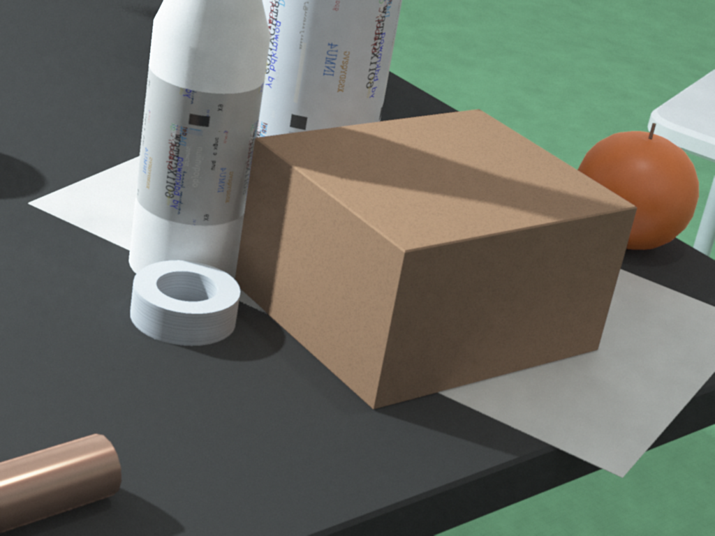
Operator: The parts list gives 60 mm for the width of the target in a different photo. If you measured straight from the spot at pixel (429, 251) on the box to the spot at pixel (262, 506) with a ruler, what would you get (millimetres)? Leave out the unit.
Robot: 143
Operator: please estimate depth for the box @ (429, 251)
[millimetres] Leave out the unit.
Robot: 704
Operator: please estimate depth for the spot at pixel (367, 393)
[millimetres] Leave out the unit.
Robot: 737
